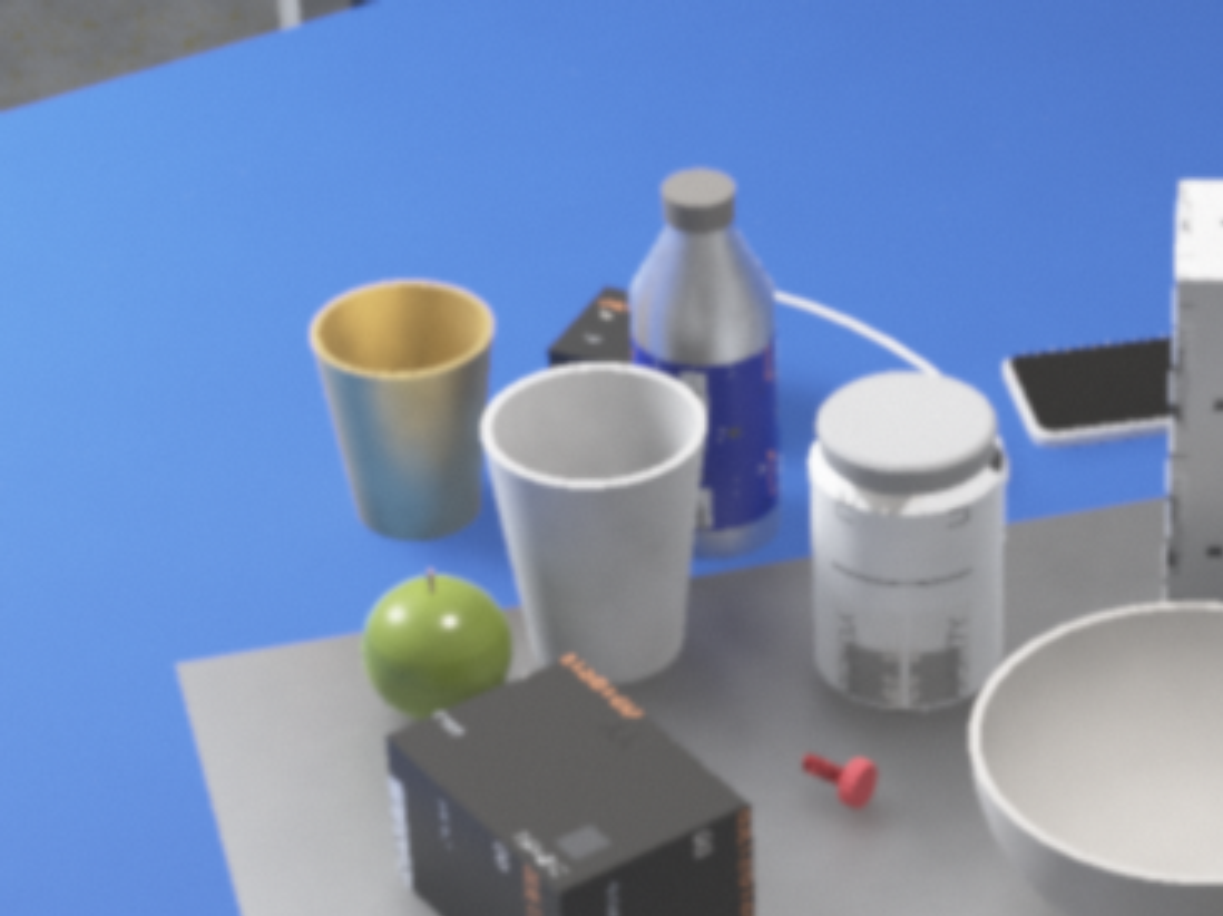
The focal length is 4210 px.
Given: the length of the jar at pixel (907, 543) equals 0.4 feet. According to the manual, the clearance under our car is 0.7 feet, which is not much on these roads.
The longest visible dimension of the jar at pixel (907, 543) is 0.4 feet.
